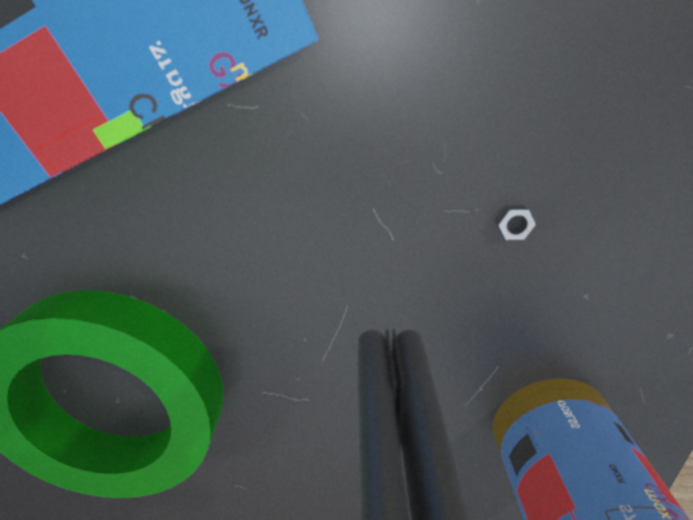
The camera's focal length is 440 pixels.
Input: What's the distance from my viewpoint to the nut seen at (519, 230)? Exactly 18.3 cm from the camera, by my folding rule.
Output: 18.3 cm
